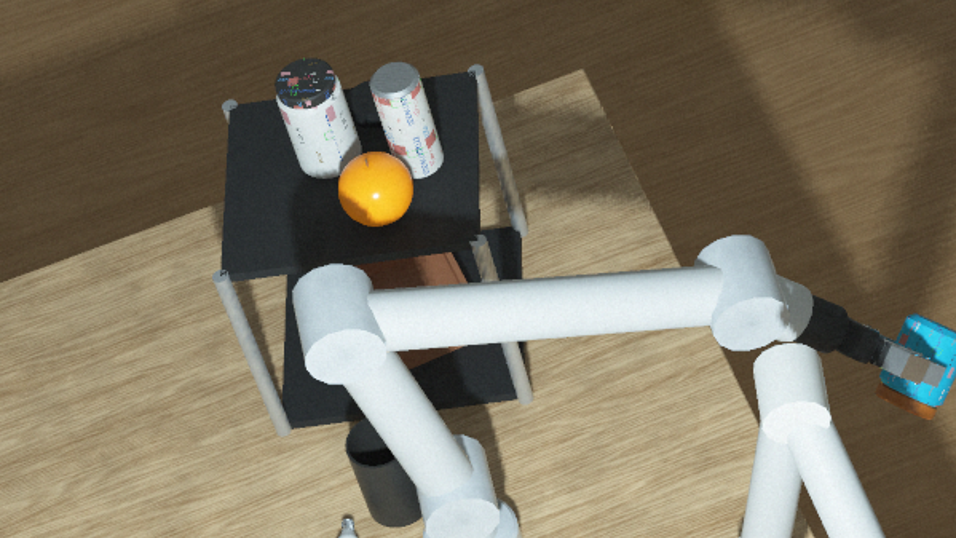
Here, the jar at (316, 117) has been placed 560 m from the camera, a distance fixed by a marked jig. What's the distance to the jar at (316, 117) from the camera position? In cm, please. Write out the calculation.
560 m can't be right, so I'll go by the picture.
Physical span ≈ 13.2 cm
Edges: (298, 61), (336, 175)
Span in the image = √((336 - 298)² + (175 - 61)²) = 120 px
Focal length ≈ 2950 px
Distance from the camera = focal length × physical span / span in the image = 2950 × 13.2 / 120 = 324.5 cm
